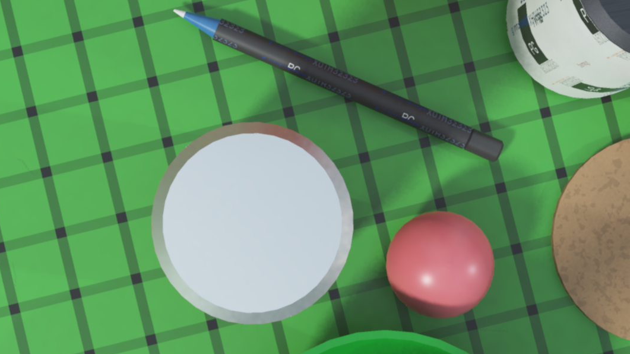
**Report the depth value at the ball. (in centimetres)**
I'd say 49.5cm.

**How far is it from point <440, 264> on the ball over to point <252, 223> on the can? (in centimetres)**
Approximately 10.9cm.

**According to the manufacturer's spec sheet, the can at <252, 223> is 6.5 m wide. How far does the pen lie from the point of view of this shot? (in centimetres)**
53.1cm, roughly.

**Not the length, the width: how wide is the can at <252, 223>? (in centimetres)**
Roughly 6.5cm. The 6.5 m figure must have the wrong number or unit.

